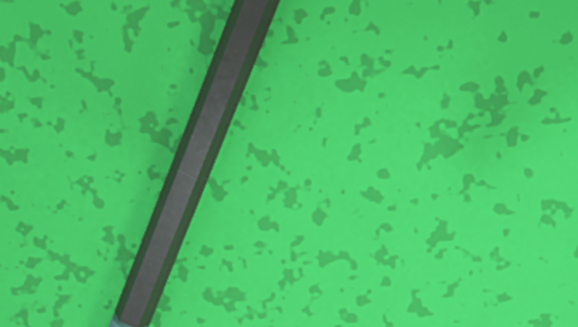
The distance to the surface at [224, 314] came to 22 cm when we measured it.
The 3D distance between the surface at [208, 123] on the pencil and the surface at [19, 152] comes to 5 cm.
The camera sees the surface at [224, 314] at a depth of 22 cm.
